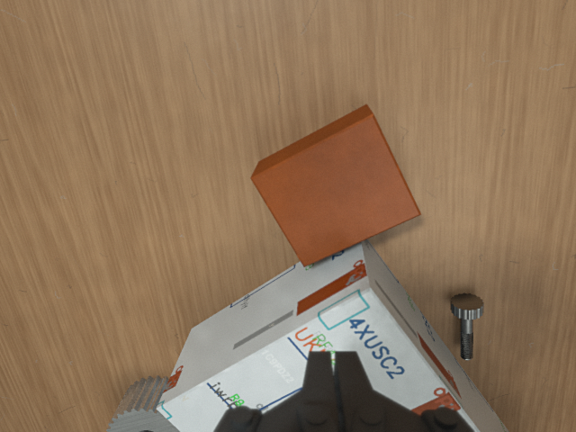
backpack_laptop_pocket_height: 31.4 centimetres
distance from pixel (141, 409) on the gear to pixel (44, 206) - 11.2 centimetres.
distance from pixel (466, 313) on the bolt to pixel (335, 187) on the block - 9 centimetres.
